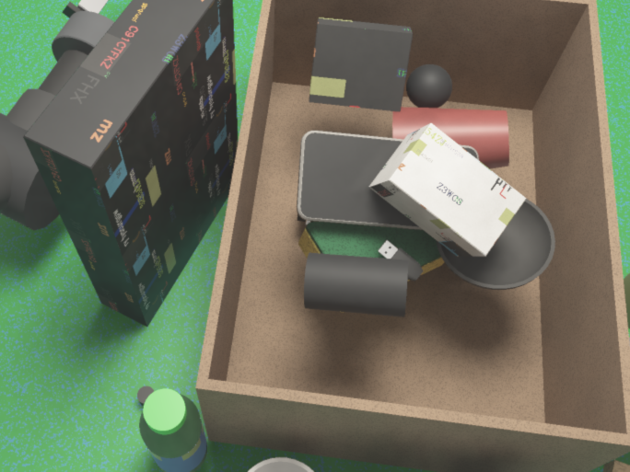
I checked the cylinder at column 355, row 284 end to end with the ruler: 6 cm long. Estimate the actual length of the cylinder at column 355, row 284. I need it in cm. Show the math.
Real size = 6.0 cm (your figure)
There's nothing to calculate: the length is 6.0 cm.
